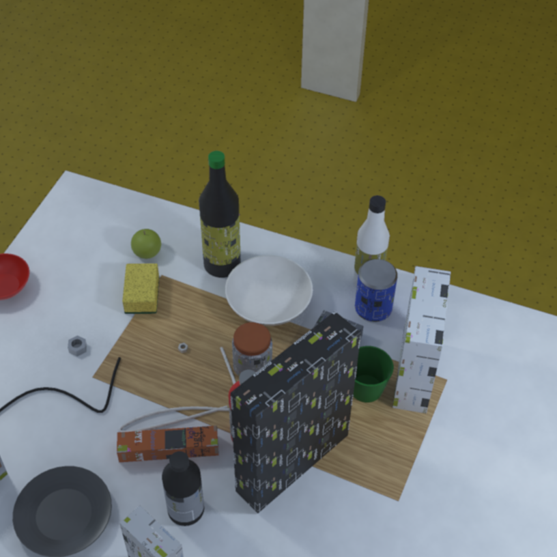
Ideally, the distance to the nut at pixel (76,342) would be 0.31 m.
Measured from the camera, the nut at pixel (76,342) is 1.87 m away.
